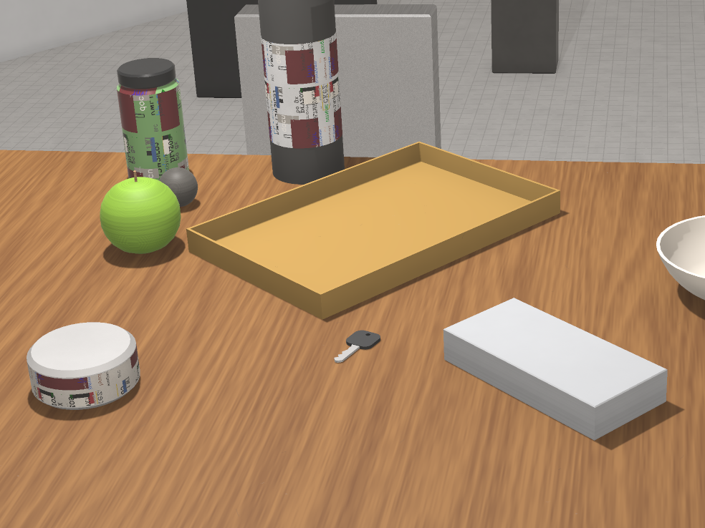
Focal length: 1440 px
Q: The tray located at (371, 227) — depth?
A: around 1371 mm
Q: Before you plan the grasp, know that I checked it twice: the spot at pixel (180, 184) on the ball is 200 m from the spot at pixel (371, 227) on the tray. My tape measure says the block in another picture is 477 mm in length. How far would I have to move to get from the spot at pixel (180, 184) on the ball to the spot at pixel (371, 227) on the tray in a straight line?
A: Roughly 200 mm. The 200 m figure must have the wrong number or unit.
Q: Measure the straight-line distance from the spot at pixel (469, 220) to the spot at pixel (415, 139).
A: around 1144 mm
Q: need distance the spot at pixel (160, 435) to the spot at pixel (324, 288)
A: around 251 mm
